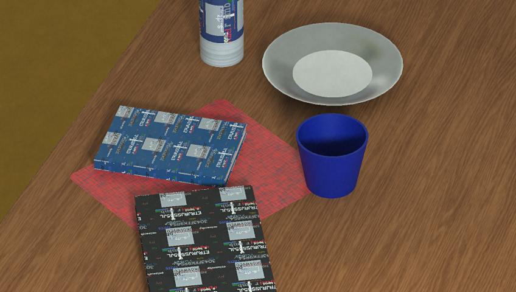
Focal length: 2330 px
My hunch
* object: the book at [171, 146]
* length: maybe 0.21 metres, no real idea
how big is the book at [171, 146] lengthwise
0.18 metres
